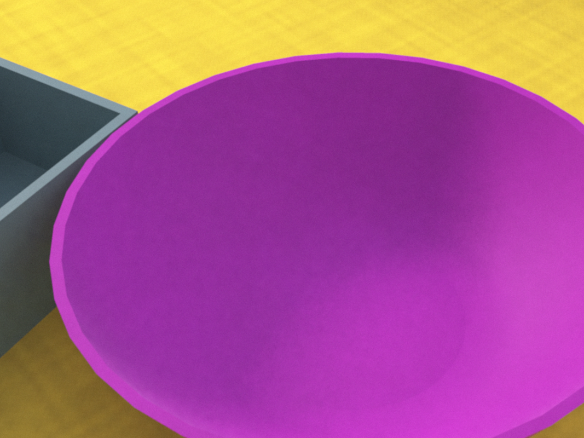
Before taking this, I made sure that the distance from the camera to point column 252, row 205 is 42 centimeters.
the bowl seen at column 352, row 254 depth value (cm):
41
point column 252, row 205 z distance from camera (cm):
42
